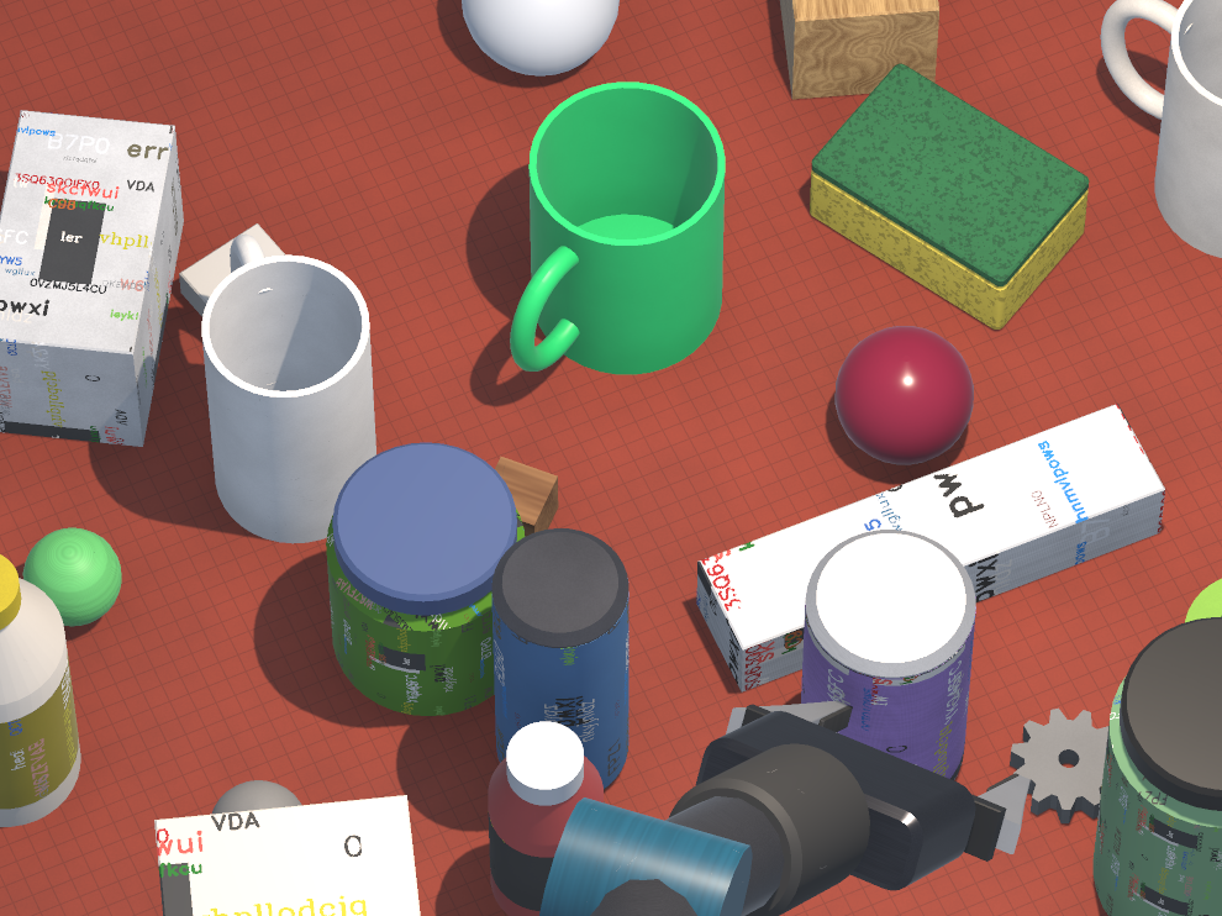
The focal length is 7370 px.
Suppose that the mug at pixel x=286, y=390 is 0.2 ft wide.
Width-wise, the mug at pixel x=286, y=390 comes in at 0.2 ft.
